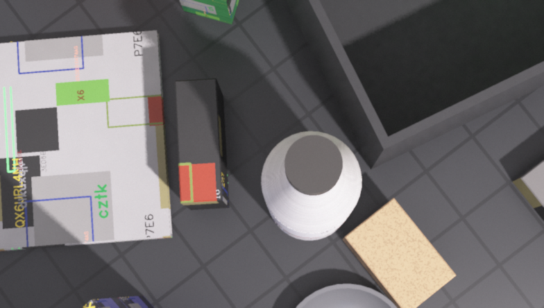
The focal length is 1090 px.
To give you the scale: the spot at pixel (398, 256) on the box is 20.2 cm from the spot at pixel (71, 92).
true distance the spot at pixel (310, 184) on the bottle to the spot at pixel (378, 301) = 17.6 cm
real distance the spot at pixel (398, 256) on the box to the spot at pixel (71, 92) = 20.2 cm
